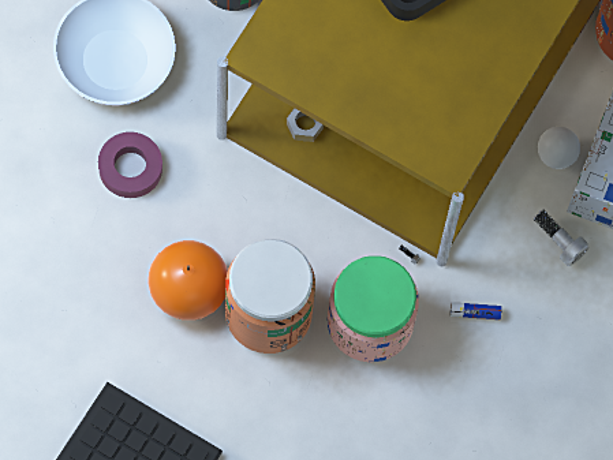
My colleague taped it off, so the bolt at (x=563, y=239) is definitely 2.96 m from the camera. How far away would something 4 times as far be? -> 11.84 m
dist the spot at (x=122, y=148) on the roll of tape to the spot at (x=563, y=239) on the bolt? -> Roughly 0.44 m
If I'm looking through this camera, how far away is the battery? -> Roughly 2.94 m
